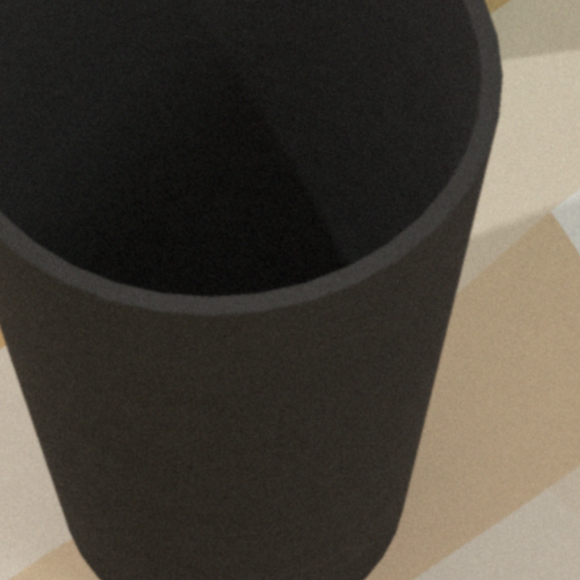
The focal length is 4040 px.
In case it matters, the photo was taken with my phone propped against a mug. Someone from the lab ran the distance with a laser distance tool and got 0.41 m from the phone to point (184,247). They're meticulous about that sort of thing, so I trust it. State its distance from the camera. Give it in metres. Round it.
0.41 m
